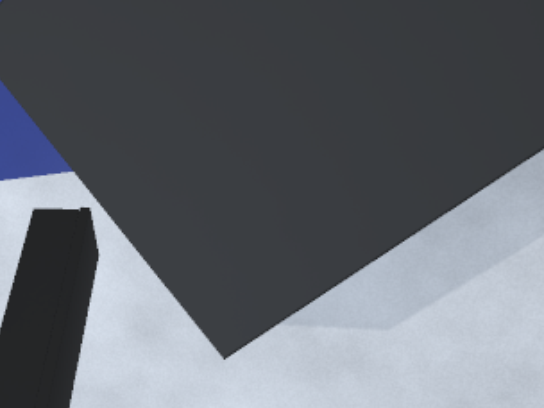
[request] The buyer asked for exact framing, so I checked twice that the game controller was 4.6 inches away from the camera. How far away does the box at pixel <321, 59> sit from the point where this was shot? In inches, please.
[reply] 8.5
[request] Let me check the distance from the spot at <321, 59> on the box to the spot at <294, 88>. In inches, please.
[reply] 0.4
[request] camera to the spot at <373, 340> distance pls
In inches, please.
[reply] 10.4
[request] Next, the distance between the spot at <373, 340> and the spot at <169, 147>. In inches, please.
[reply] 3.4
